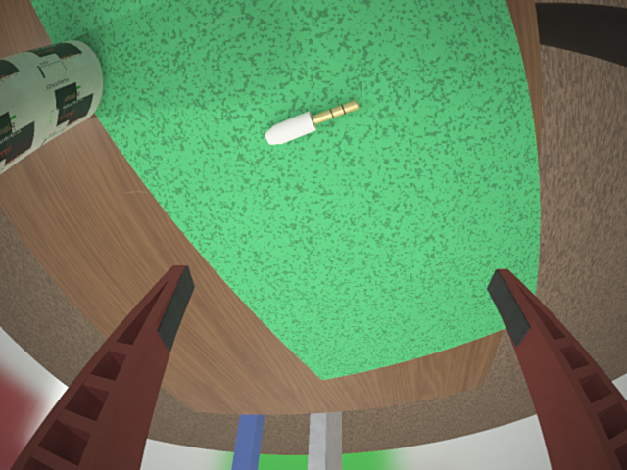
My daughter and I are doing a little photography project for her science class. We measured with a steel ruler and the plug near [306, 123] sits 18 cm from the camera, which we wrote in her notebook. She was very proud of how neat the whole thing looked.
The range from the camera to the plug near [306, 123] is 18 cm.
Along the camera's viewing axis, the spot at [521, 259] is 25.6 cm out.
